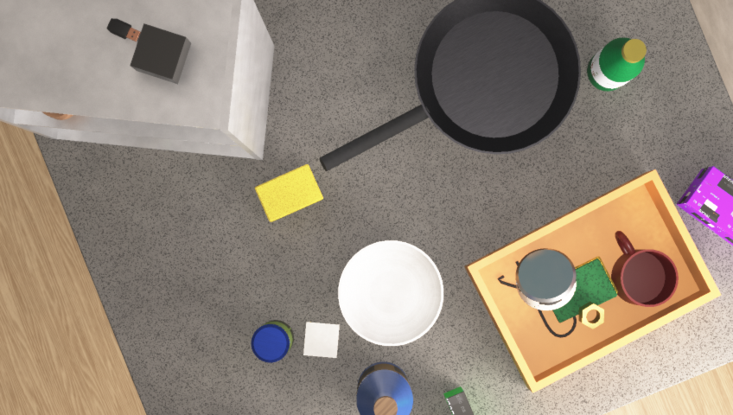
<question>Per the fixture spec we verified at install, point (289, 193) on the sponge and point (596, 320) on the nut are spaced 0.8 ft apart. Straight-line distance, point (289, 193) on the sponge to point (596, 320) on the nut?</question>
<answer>0.8 ft</answer>
